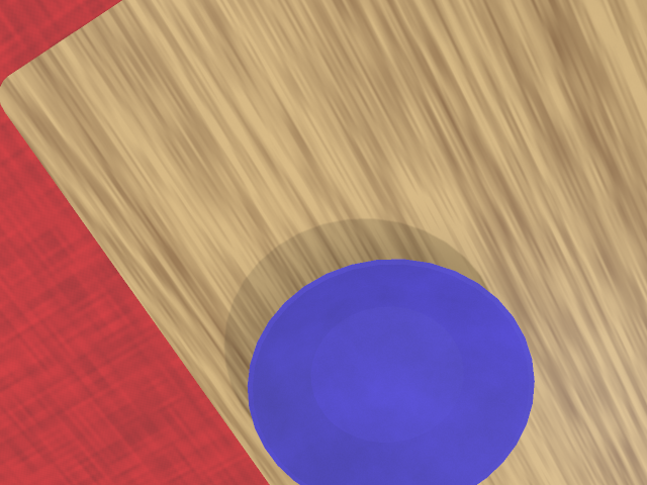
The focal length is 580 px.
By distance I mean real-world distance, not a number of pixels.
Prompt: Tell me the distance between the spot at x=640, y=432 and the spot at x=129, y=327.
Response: 0.326 meters

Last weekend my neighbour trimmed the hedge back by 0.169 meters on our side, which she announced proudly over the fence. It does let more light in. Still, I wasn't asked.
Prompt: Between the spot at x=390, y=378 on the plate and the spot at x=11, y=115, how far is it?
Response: I get 0.263 meters.

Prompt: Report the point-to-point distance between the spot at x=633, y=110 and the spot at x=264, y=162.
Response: Straight line: 0.2 meters.

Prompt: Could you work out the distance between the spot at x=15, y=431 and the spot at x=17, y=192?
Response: Straight line: 0.16 meters.

